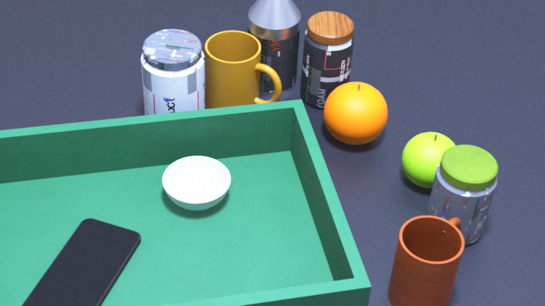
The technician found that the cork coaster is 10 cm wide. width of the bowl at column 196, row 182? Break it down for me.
Distance ≈ 105.3 cm
Edge pixels: (162, 183), (229, 183)
Span in pixels = 229 - 162 = 67 px
Focal length ≈ 890 px
True span = distance · span in pixels / focal length = 105.3 · 67 / 890 = 7.9 cm
